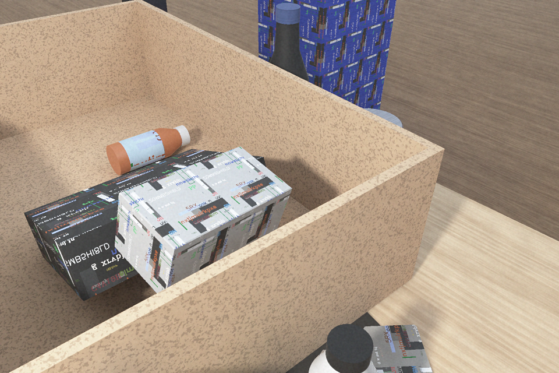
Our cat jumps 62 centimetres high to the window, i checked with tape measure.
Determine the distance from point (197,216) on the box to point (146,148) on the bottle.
34.4 centimetres

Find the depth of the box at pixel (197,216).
37.4 centimetres

